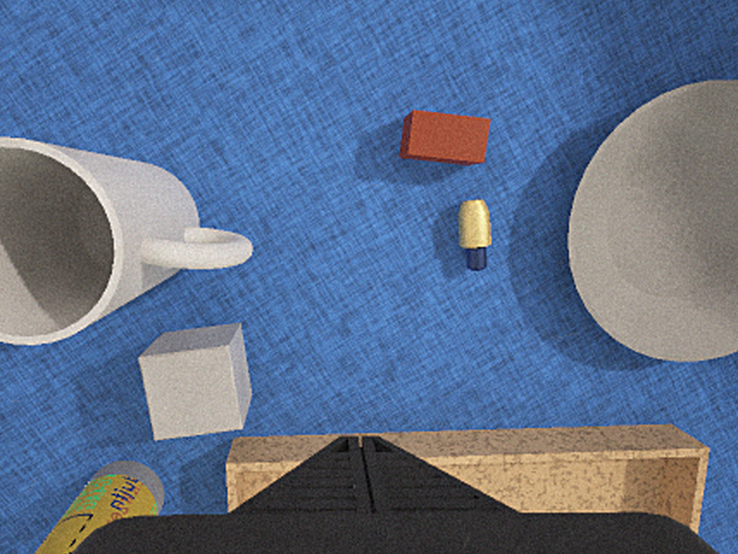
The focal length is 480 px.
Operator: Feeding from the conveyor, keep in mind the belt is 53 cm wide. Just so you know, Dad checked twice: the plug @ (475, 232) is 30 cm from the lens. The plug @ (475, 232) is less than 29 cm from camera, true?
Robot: No
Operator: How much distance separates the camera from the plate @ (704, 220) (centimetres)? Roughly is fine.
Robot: 33 cm
